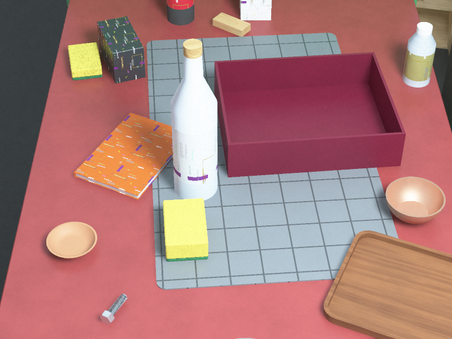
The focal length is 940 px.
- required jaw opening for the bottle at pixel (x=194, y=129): 0.07 m.
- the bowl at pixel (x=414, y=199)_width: 0.1 m.
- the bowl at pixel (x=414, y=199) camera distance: 1.63 m.
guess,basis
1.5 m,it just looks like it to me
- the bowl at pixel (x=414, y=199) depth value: 1.63 m.
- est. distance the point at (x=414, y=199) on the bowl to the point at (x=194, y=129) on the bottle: 0.41 m.
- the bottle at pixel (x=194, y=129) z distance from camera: 1.53 m.
